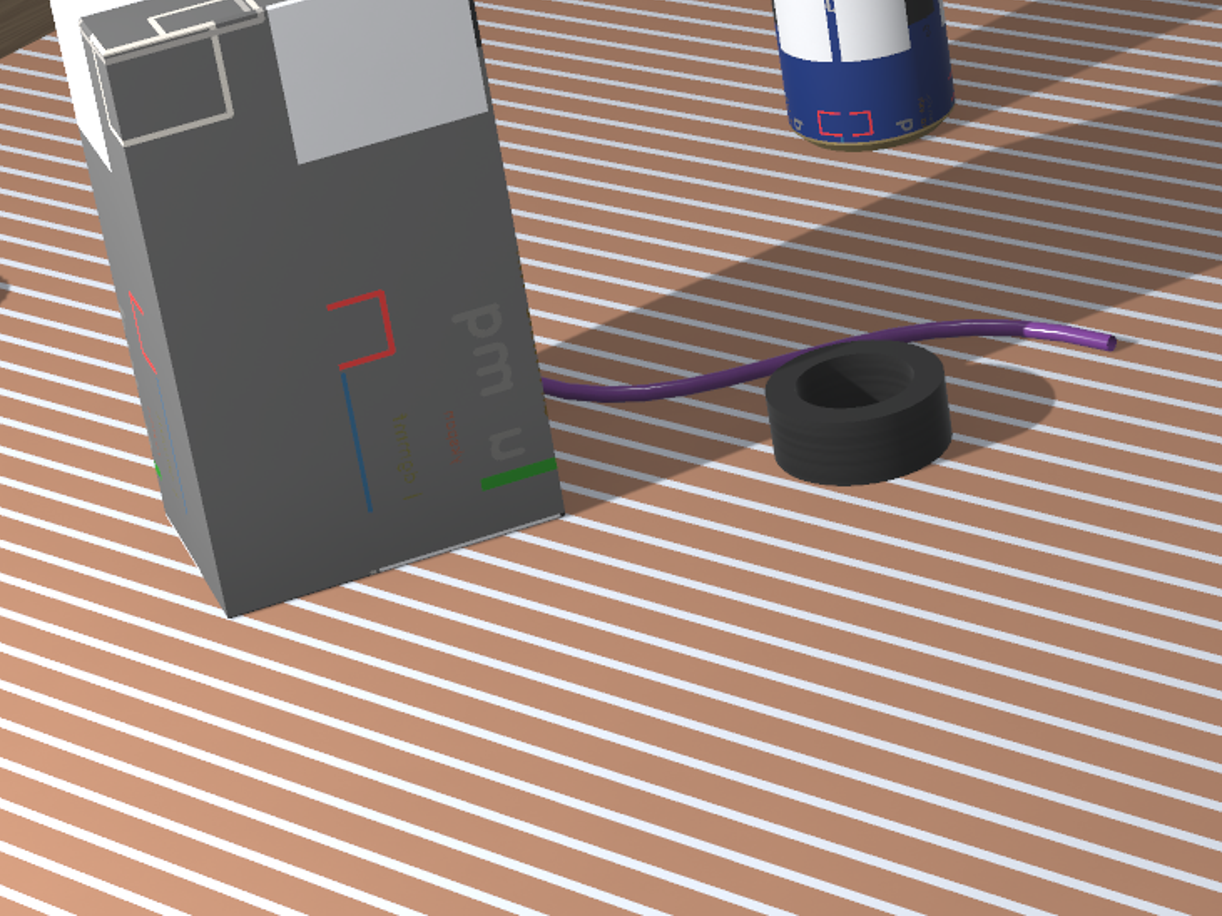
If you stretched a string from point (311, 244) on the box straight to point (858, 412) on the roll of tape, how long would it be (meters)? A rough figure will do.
0.15 m
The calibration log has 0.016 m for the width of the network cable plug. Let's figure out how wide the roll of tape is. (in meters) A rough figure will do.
0.05 m
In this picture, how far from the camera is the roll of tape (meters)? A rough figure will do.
1.06 m
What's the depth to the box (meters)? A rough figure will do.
1.02 m
